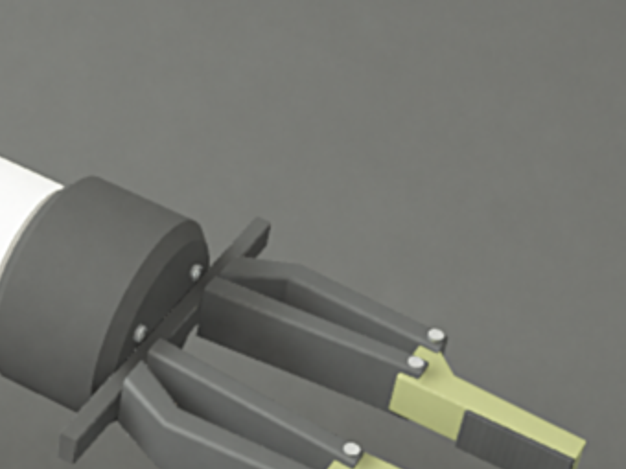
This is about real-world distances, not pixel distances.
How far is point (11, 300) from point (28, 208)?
Roughly 0.031 meters
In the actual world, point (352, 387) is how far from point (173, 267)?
Roughly 0.066 meters
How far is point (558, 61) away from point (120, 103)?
Roughly 0.218 meters
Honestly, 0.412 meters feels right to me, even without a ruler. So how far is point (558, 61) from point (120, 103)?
Roughly 0.218 meters
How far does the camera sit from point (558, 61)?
Roughly 1.109 meters
